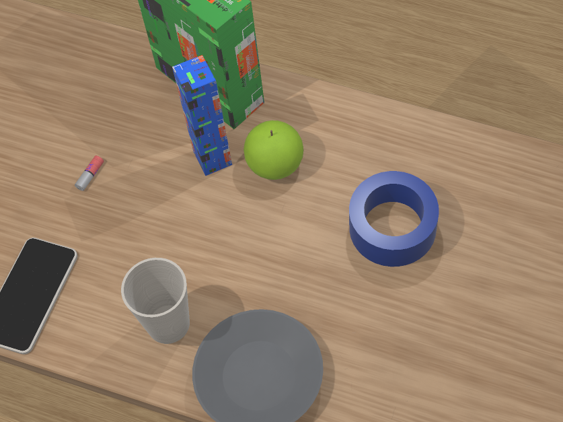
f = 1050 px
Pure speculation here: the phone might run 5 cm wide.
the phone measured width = 7 cm
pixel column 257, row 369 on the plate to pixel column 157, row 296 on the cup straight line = 15 cm
